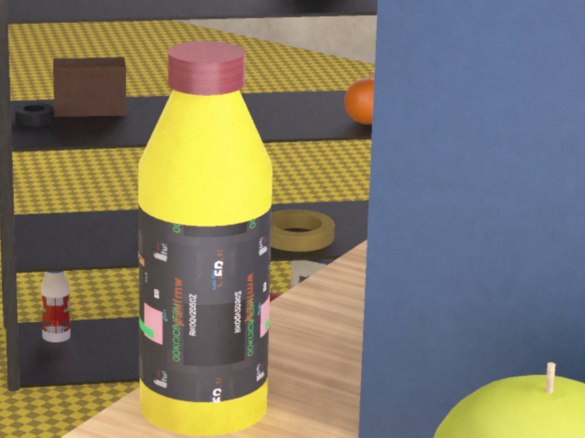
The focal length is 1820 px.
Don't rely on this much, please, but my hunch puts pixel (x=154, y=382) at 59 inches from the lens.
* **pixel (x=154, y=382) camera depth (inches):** 28.9
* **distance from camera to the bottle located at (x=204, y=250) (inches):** 27.7
